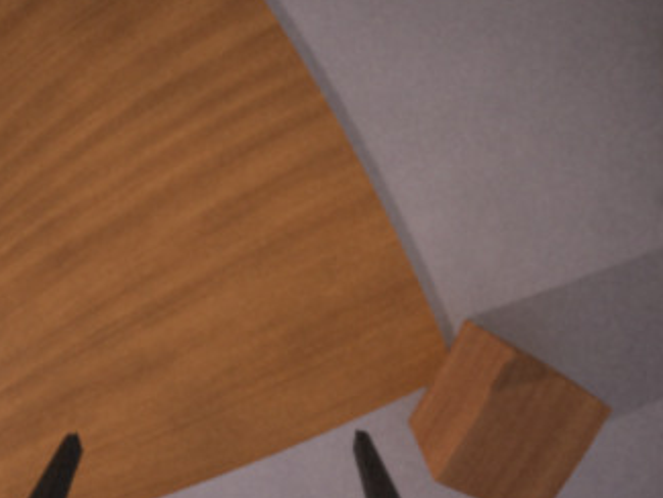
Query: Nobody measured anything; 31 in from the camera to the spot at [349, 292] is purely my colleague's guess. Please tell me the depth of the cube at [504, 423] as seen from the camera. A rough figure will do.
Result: approximately 6 in
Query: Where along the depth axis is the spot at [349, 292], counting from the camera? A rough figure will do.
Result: approximately 7 in
